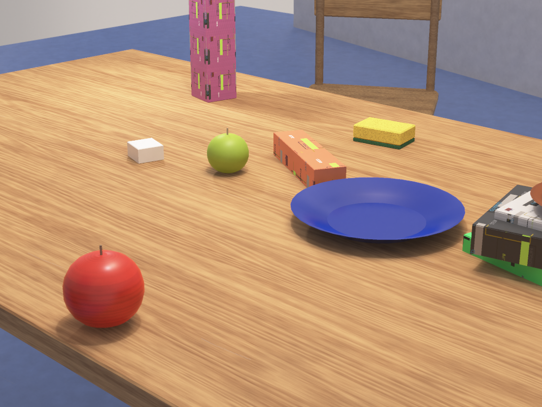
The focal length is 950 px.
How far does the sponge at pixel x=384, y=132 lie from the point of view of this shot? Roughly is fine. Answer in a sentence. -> The z-distance from the camera to the sponge at pixel x=384, y=132 is 151 cm.
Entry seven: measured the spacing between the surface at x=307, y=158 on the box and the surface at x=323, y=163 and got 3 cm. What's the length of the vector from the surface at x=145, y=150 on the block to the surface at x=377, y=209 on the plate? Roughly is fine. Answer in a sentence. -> Taking depth into account, the surface at x=145, y=150 on the block and the surface at x=377, y=209 on the plate are 37 cm apart.
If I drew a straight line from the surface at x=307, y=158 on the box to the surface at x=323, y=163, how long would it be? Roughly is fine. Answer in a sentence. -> Measured point to point, the surface at x=307, y=158 on the box and the surface at x=323, y=163 are 3 cm apart.
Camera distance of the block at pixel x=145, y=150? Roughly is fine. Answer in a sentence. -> In camera coordinates, the block at pixel x=145, y=150 has a depth of 138 cm.
